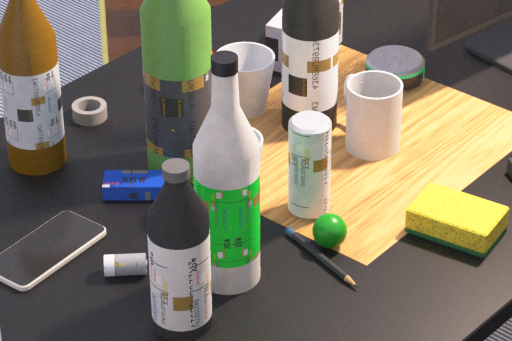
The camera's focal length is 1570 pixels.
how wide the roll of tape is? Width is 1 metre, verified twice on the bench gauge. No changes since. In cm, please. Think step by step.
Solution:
1 metre can't be right, so I'll go by the picture.
Distance from the camera ≈ 215.8 cm
Opposite edges: (72, 111), (106, 111)
Span in the image = 106 − 72 = 34 px
True span = distance from the camera × span in the image ÷ focal length = 215.8 × 34 ÷ 1570 = 4.7 cm
